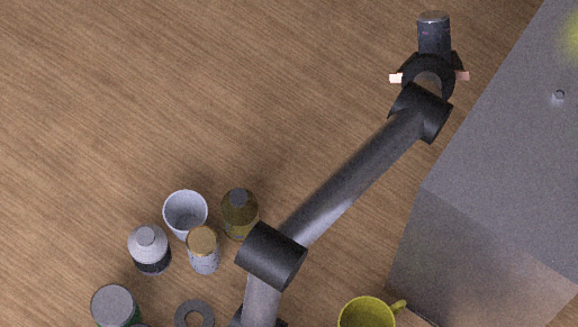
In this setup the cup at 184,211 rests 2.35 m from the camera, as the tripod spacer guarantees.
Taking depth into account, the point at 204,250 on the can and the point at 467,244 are 0.53 m apart.
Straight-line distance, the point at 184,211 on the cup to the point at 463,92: 0.54 m.
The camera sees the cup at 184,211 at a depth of 2.35 m.
